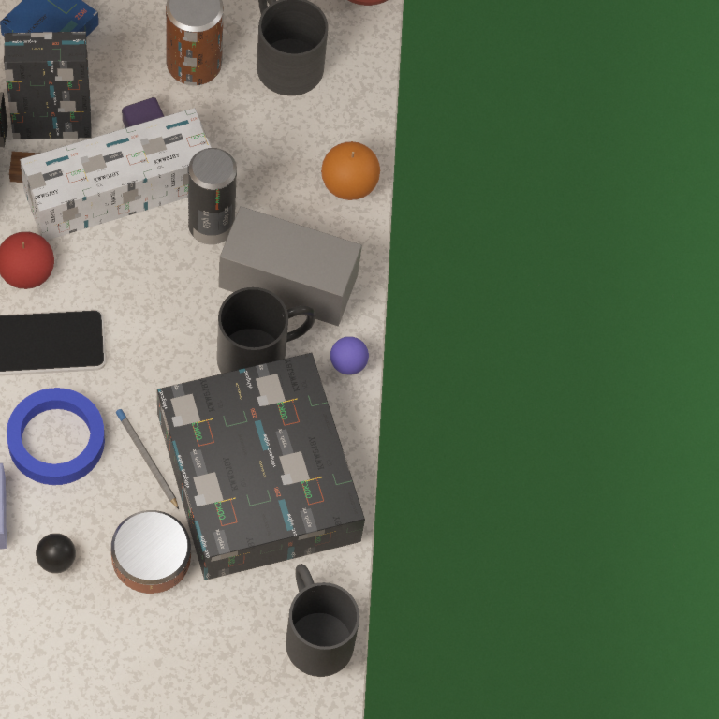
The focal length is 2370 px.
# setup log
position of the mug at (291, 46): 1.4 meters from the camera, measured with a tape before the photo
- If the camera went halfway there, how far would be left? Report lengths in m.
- 0.7 meters
